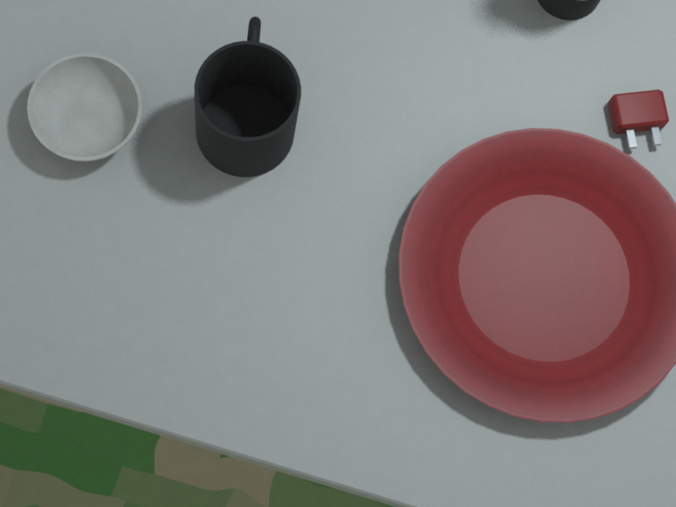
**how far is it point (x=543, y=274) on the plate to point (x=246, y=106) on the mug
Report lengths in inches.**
11

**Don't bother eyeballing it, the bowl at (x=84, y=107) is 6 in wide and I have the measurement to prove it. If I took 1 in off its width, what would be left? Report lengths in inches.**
5

